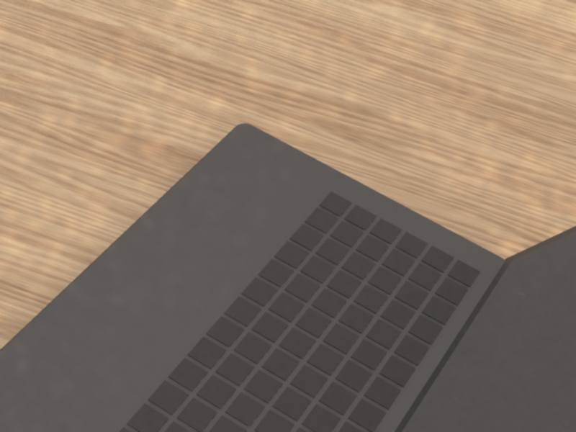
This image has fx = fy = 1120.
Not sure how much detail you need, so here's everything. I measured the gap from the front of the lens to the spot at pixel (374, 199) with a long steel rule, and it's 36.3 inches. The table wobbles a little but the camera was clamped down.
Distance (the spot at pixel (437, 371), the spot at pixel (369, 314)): 2.7 inches
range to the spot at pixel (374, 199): 36.3 inches
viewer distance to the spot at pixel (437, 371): 31.7 inches
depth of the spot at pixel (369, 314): 32.9 inches
